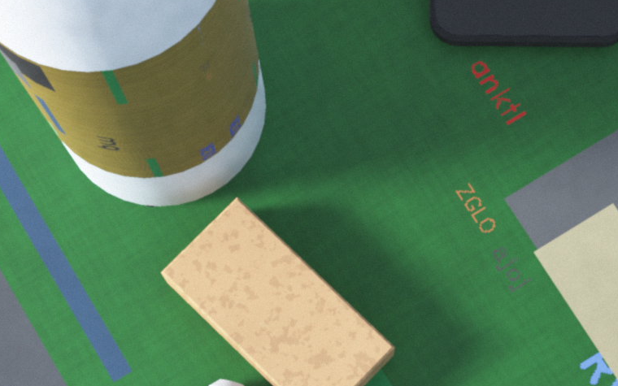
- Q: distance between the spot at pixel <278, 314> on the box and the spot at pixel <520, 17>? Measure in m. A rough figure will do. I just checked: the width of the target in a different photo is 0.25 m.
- 0.14 m.
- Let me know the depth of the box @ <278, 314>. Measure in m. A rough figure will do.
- 0.52 m.
